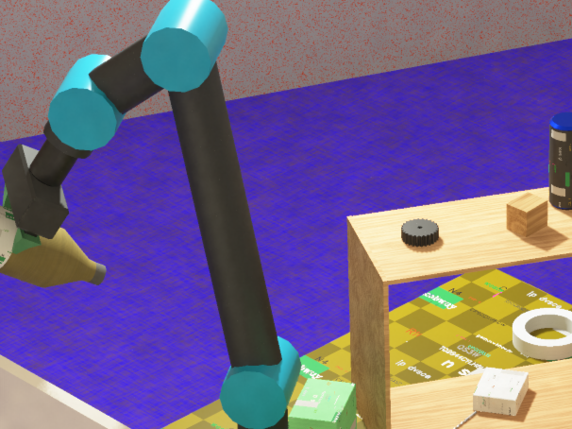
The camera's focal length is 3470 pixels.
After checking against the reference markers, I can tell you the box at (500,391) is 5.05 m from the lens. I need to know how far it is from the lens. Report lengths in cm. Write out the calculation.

Depth ≈ 505.0 cm (given)
No estimate is needed, so the answer is 505.0 cm.
